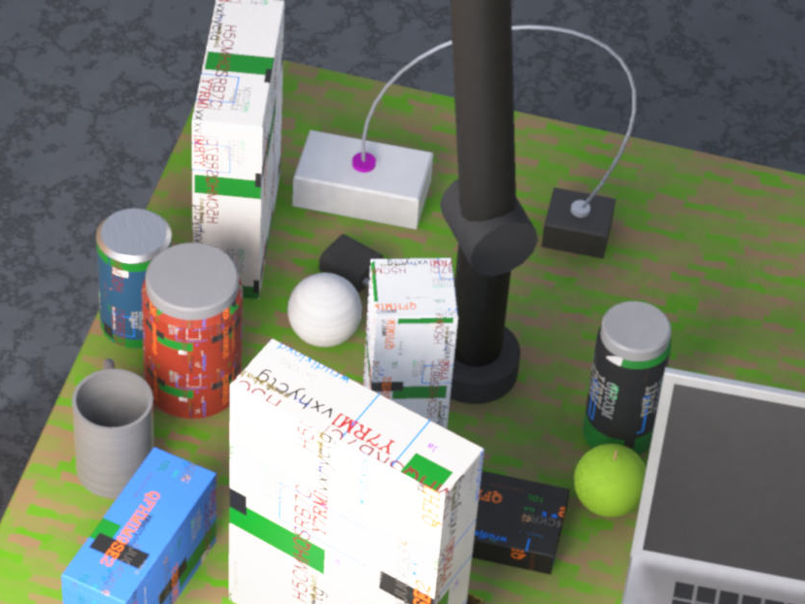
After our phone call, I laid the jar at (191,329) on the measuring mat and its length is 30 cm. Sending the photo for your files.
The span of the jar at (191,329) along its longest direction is 30 cm.
